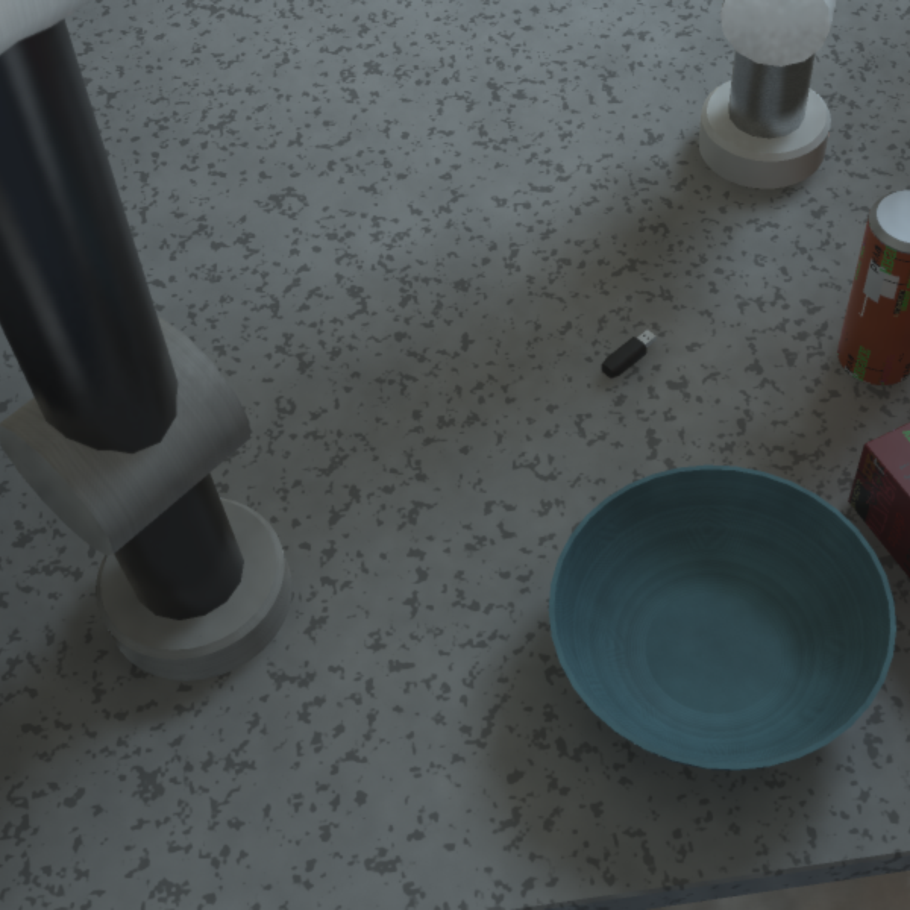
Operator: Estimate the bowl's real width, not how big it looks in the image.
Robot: Around 0.19 m across.
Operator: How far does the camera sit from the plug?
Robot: 0.93 m, roughly.
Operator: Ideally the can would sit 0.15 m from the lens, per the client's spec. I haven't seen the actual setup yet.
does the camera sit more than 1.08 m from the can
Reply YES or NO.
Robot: NO
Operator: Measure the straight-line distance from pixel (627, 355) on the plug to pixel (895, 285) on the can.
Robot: They're about 0.18 m apart.
